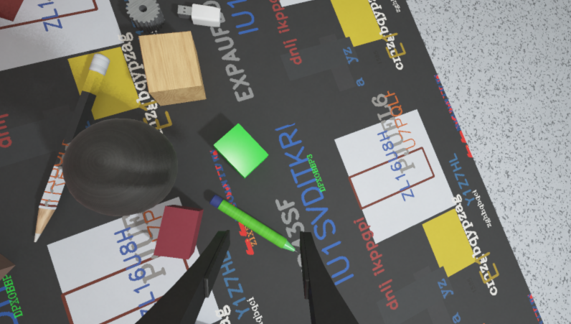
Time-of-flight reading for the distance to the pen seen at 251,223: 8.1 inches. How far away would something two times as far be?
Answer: 16.2 inches
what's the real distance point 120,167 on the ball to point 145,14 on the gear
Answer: 5.4 inches
